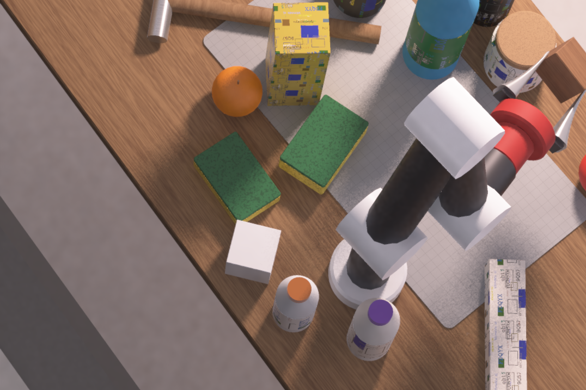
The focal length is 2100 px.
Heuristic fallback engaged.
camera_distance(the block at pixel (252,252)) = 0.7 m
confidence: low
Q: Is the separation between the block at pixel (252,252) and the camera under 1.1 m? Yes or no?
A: No
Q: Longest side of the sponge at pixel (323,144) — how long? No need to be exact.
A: That's around 0.1 m.
